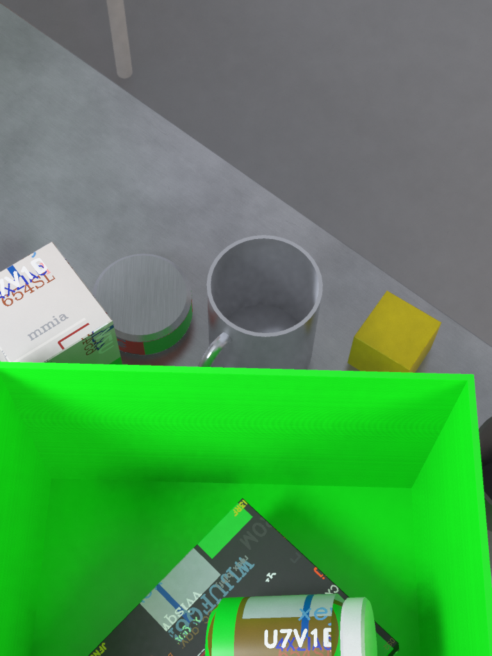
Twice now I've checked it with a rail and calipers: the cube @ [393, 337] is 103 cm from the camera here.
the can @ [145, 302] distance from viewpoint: 107 cm
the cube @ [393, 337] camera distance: 103 cm
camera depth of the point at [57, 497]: 101 cm
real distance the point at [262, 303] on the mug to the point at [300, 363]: 11 cm
